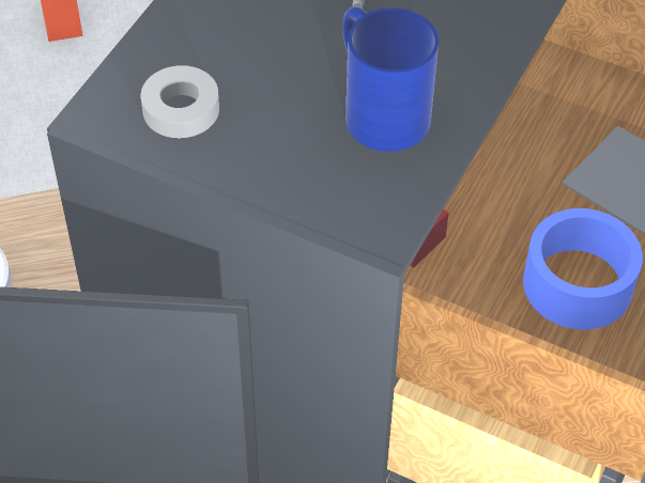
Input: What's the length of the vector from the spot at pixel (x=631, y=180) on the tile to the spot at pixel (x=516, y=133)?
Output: 11.9 centimeters
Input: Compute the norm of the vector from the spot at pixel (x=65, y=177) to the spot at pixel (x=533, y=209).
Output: 42.9 centimeters
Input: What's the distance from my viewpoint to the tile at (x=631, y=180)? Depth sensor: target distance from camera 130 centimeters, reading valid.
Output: 130 centimeters
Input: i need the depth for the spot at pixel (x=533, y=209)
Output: 128.2 centimeters
